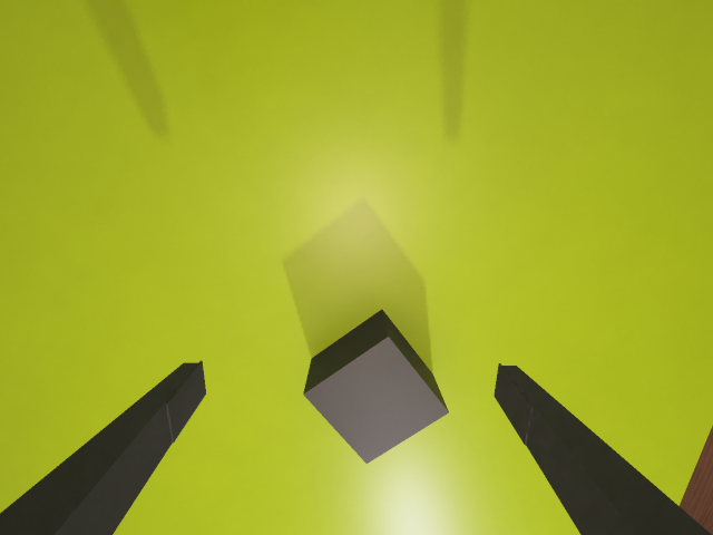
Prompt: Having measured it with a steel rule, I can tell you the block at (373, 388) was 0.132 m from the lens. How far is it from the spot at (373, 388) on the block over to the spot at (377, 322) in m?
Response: Approximately 0.027 m

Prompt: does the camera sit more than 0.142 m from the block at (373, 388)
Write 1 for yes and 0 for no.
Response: 0

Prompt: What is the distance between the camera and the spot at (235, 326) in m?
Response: Approximately 0.155 m

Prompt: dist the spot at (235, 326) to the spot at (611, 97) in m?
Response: Approximately 0.183 m

